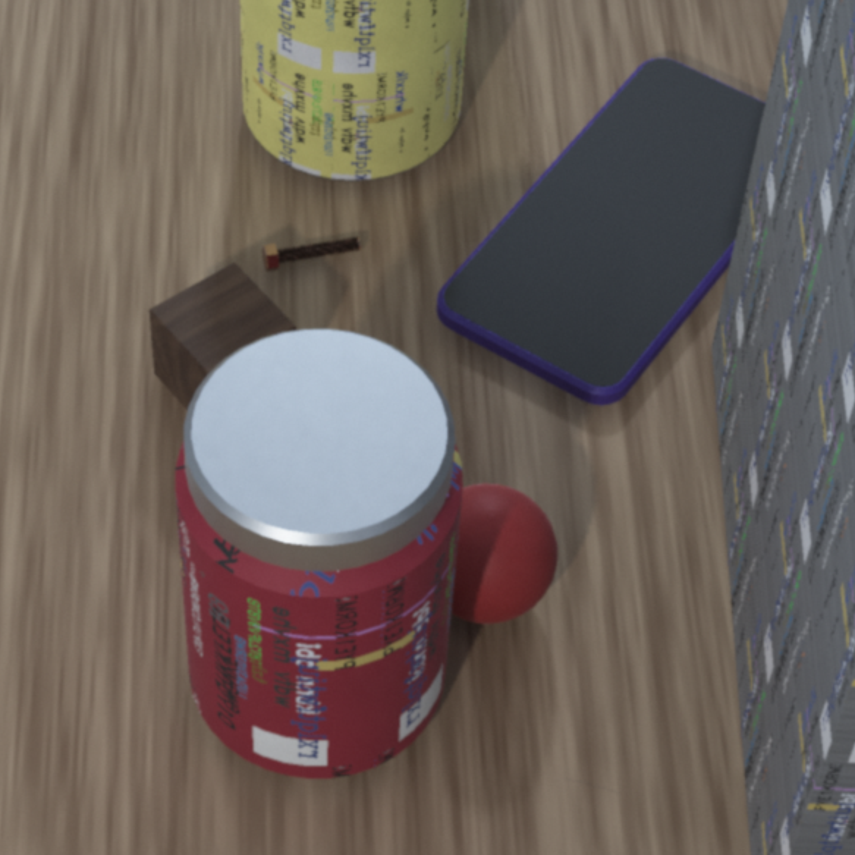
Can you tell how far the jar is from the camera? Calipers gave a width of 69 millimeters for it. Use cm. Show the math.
True span ≈ 6.9 cm (as stated)
Edge pixels: (181, 553), (455, 553)
Span in the image = 455 - 181 = 274 px
Focal length ≈ 2350 px
Distance from the camera = focal length * true span / span in the image = 2350 * 6.9 / 274 = 59.2 cm
